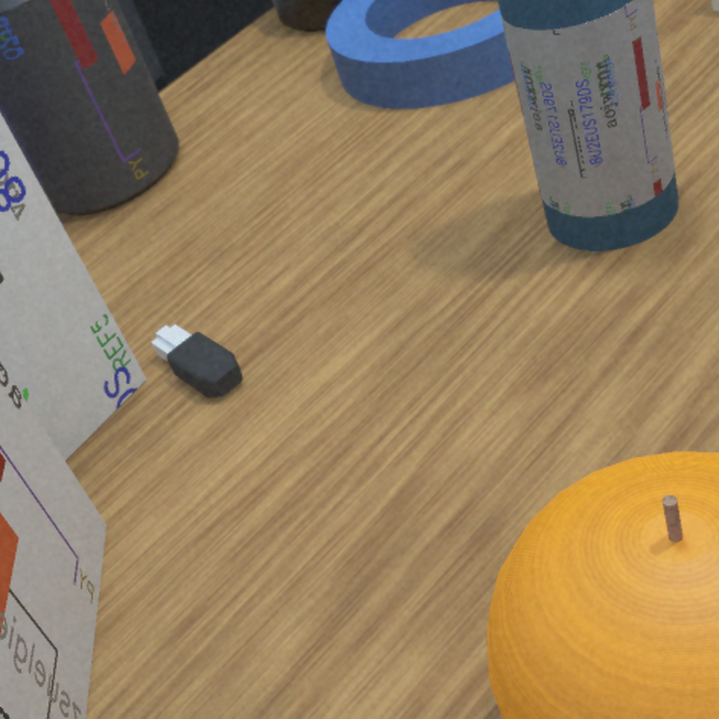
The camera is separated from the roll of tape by 48.2 cm.
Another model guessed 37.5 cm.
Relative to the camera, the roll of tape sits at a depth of 48.2 cm.
